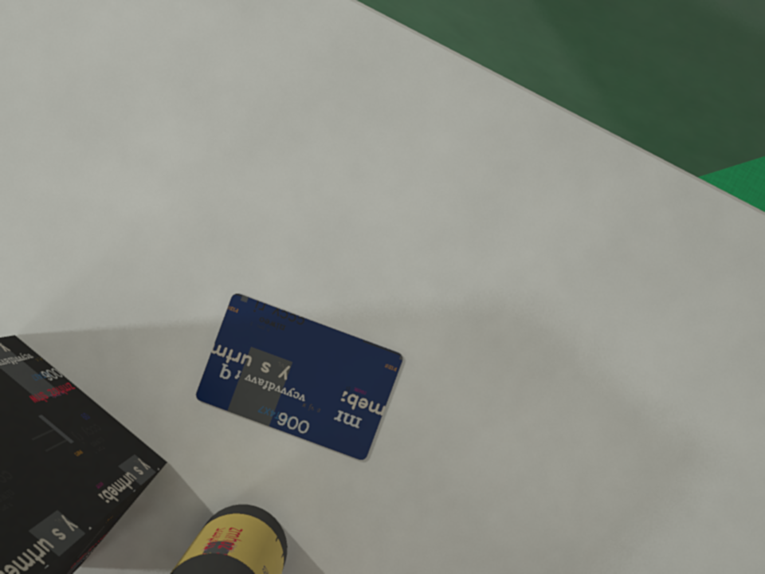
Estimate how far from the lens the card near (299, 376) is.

About 35.9 cm

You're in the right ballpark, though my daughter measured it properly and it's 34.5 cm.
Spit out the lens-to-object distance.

34.5 cm

